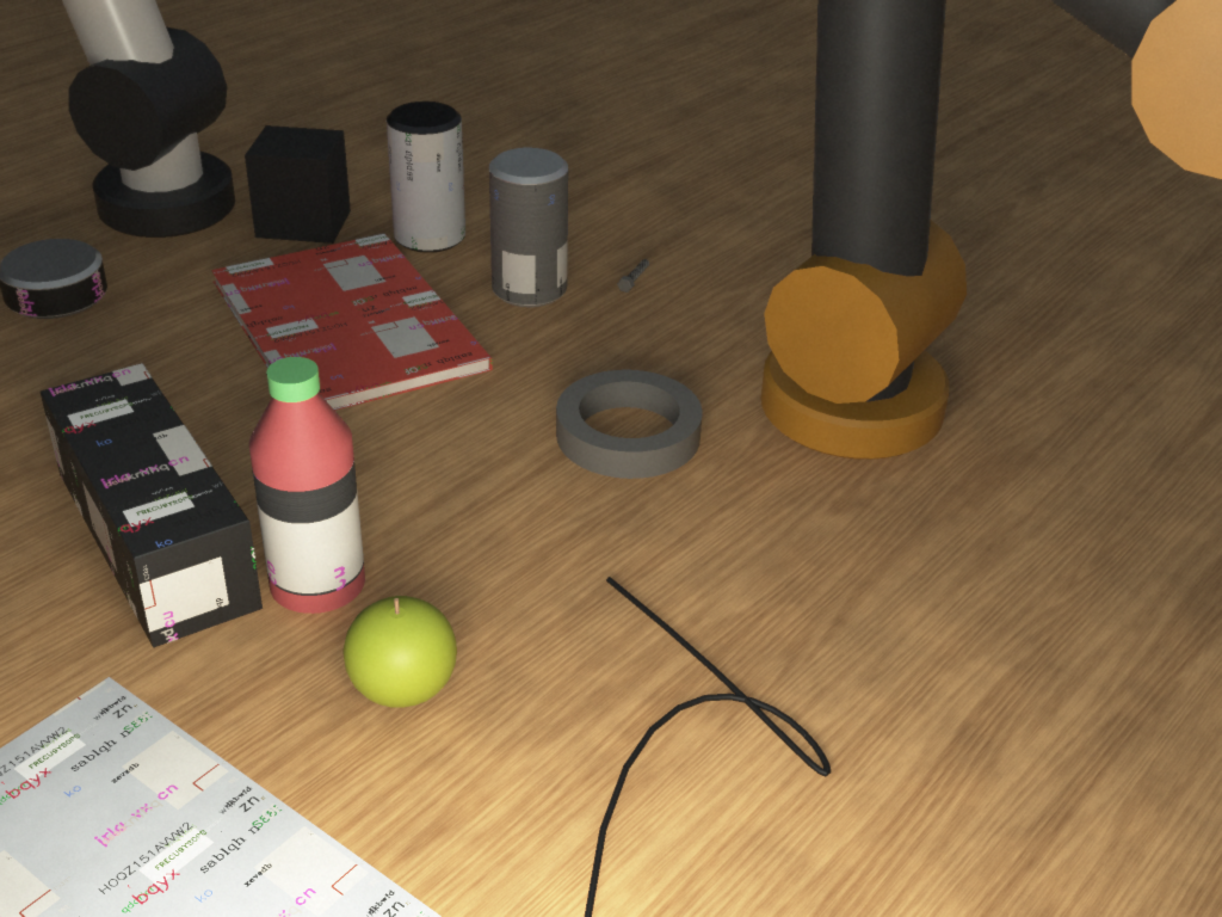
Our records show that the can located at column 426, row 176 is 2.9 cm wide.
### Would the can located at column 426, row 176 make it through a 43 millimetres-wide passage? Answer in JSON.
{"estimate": true}

